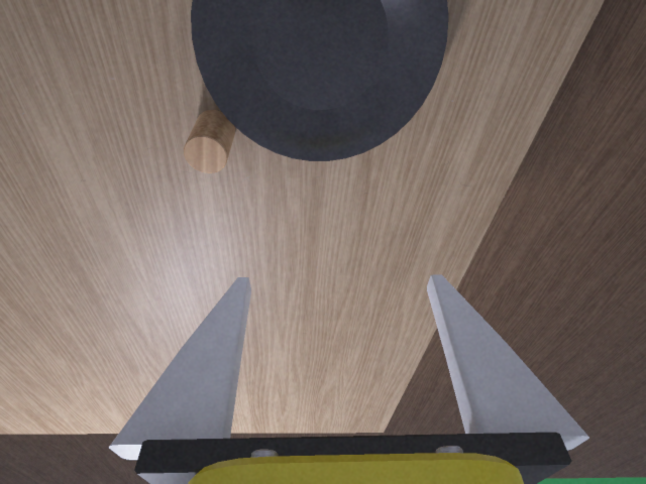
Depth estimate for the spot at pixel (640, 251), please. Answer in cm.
Depth: 162.3 cm.
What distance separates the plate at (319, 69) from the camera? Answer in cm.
Approximately 30.8 cm.
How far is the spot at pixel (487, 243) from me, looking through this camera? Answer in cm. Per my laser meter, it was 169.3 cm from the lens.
It's 169.3 cm, as stated.
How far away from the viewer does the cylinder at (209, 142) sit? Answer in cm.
The depth is 32.8 cm.
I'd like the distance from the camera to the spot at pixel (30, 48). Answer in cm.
32 cm.
